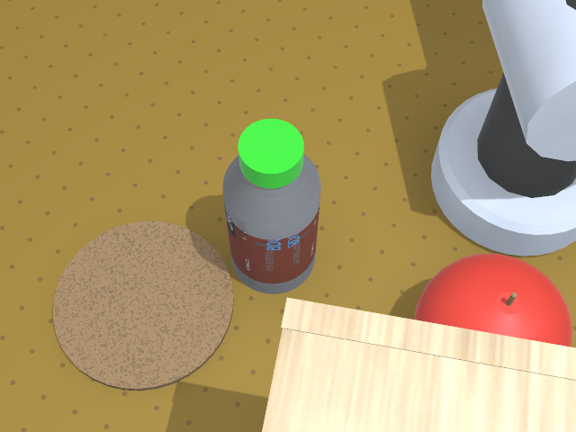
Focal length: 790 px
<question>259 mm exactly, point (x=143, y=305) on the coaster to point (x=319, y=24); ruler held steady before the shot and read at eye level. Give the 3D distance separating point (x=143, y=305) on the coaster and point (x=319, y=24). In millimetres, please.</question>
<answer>259 millimetres</answer>
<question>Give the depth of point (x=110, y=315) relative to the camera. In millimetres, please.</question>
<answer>489 millimetres</answer>
